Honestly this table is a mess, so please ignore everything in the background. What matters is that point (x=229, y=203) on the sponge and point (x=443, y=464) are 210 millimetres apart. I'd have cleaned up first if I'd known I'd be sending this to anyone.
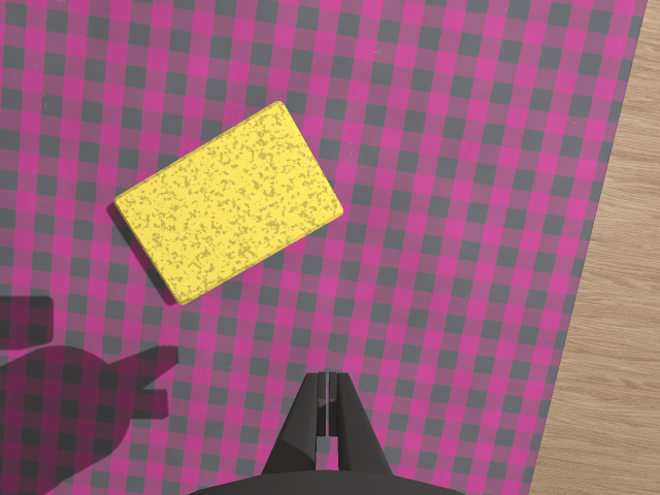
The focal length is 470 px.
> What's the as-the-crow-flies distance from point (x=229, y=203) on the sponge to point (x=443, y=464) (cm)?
21 cm
